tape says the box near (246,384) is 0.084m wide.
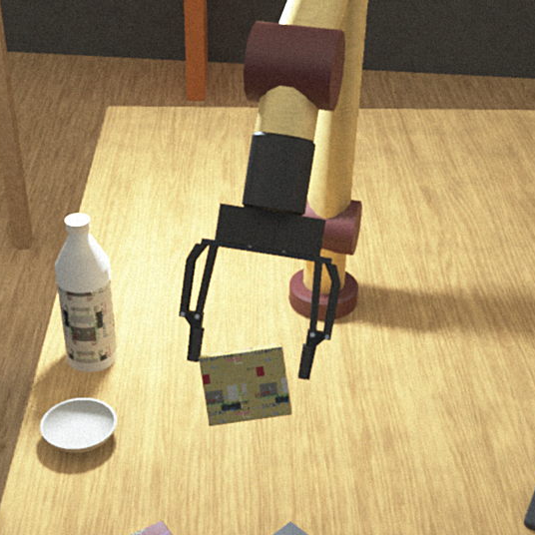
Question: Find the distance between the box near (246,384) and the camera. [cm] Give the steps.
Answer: Physical size = 8.4 cm (your figure)
Endpoints: (204, 390), (287, 378)
Size in pixels = √((287 - 204)² + (390 - 378)²) = 84 px
Focal length ≈ 960 px
Depth = focal length · physical size / size in pixels = 960 · 8.4 / 84 = 96.0 cm
